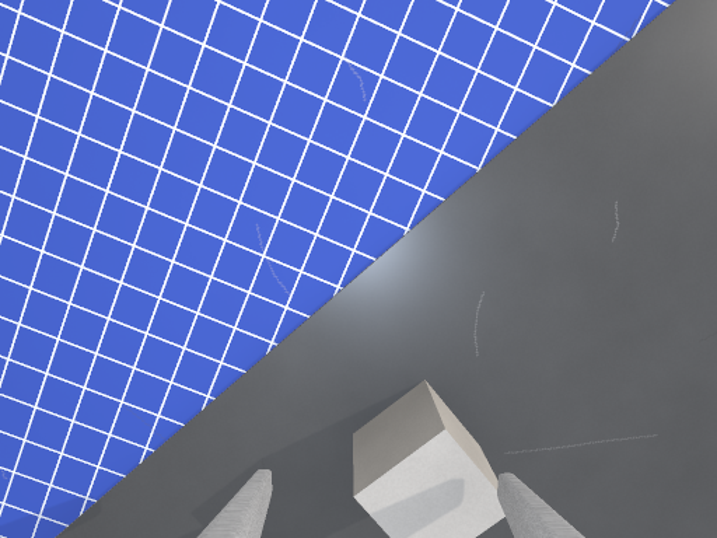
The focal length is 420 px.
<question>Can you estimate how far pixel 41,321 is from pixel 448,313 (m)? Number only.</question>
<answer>0.148</answer>
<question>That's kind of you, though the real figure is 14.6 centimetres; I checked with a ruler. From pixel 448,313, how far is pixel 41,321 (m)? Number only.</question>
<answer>0.146</answer>
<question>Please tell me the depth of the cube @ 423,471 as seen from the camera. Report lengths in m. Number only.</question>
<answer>0.123</answer>
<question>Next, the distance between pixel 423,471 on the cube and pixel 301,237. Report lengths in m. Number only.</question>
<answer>0.084</answer>
